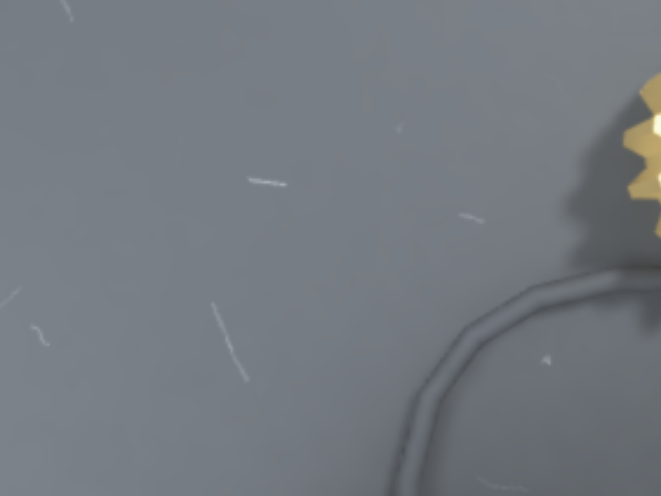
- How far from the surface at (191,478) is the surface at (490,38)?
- Just about 4 in.
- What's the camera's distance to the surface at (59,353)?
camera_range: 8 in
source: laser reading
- The stated value is 8 in.
